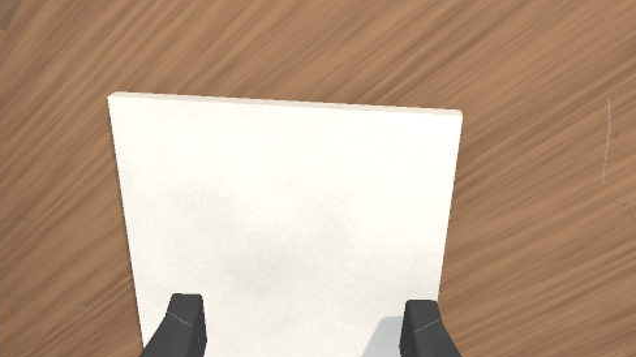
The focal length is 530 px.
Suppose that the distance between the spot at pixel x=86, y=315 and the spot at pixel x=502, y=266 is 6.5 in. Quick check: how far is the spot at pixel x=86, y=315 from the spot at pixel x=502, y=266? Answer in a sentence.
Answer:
The direct distance between the spot at pixel x=86, y=315 and the spot at pixel x=502, y=266 works out to 6.5 in.
